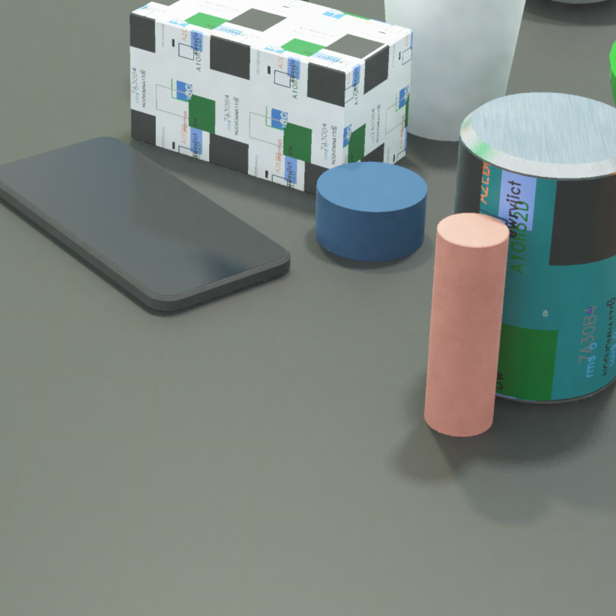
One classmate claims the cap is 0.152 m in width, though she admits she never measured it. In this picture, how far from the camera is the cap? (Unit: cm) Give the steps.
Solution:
Real size ~ 5.0 cm
Edges: (315, 209), (425, 213)
Apparent size = sqrt((425 - 315)**2 + (213 - 209)**2) = 110 px
Focal length ~ 2080 px
Depth = focal length * real size / apparent size = 2080 * 5.0 / 110 = 94.5 cm
